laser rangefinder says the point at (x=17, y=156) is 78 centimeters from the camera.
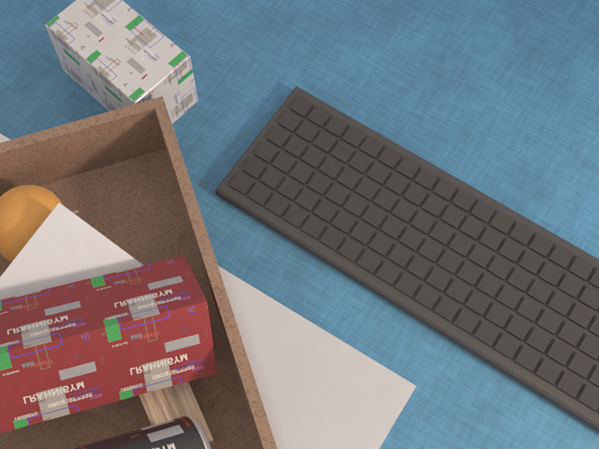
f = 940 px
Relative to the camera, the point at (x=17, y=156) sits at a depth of 78 centimeters.
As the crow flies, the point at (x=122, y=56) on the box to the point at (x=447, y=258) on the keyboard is 33 centimeters.
